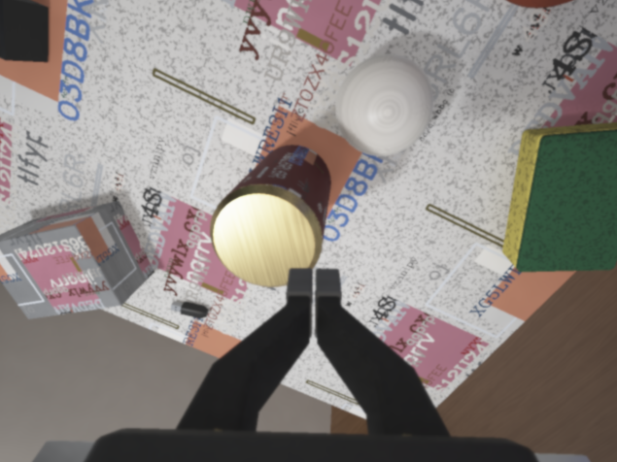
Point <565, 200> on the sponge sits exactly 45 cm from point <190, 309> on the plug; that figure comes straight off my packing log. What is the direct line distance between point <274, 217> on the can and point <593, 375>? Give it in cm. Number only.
190.5

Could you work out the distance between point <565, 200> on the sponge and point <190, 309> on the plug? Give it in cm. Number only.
45

